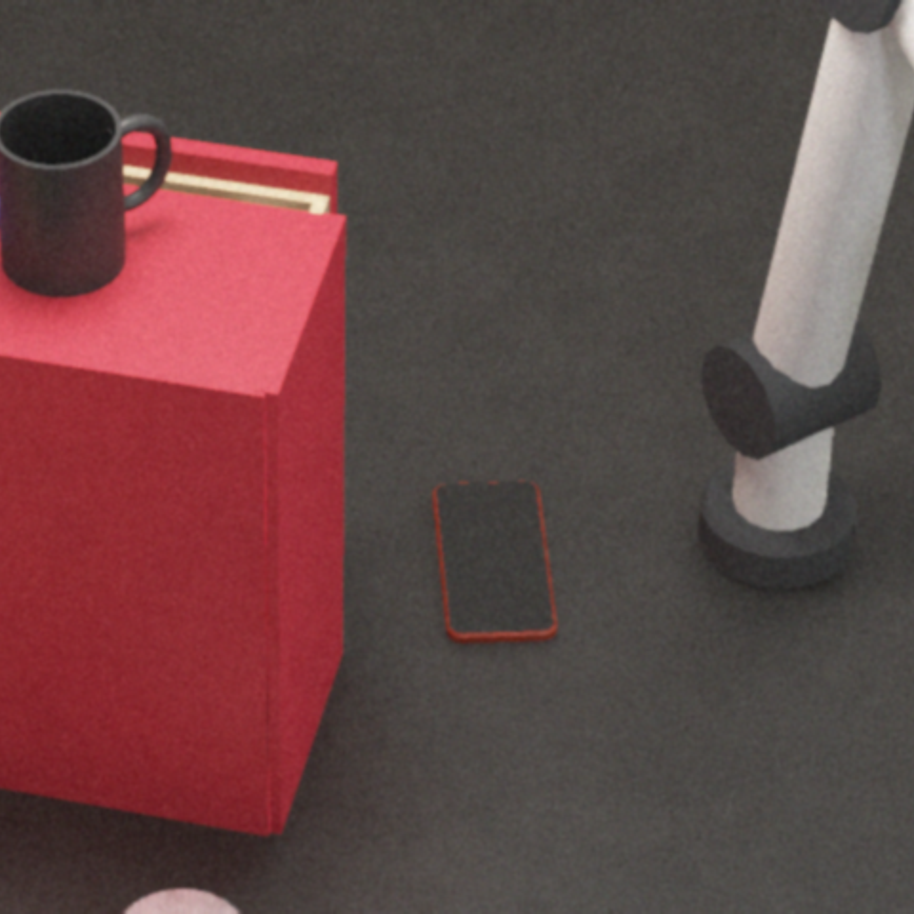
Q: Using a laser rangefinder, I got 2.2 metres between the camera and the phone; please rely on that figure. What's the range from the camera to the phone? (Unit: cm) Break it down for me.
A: Distance from the camera ≈ 220.0 cm (from the question)
So the depth is 220.0 cm.
